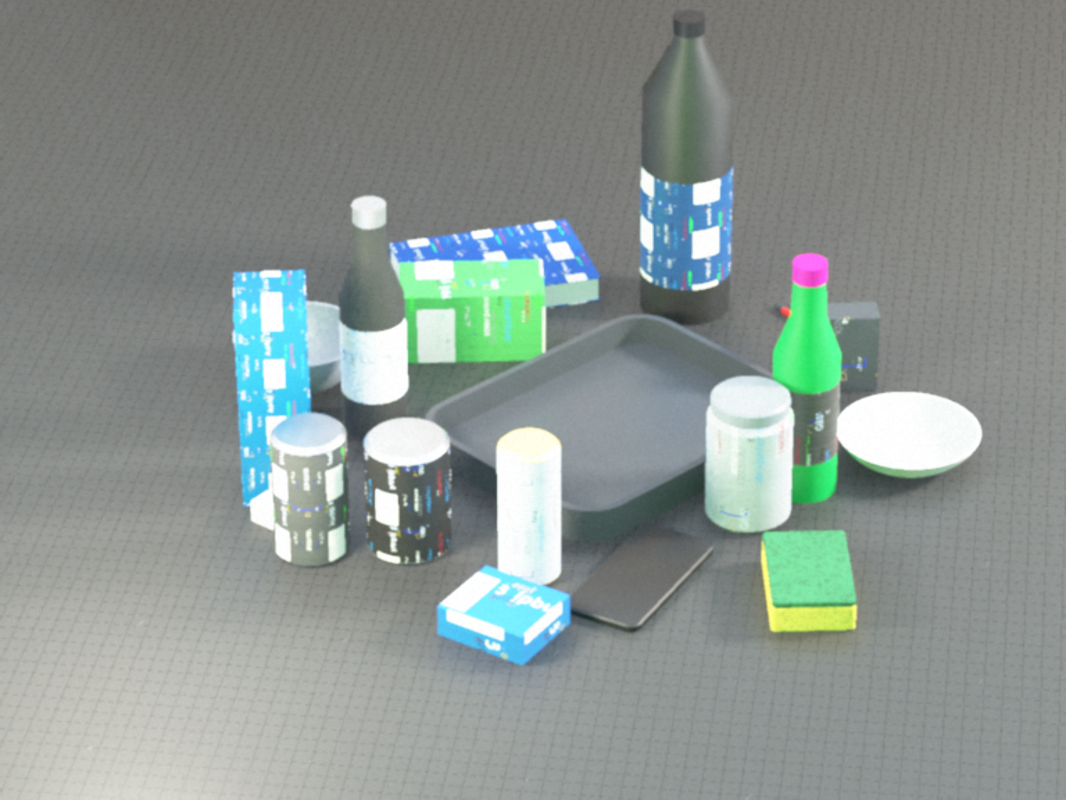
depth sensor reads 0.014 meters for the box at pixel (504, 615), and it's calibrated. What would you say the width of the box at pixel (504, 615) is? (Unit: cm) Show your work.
0.014 meters can't be right, so I'll go by the picture.
Depth ≈ 315.5 cm
Opposite edges: (451, 595), (556, 634)
Apparent size = √((556 − 451)² + (634 − 595)²) = 112 px
Focal length ≈ 3730 px
Physical size = depth × apparent size / focal length = 315.5 × 112 / 3730 = 9.5 cm
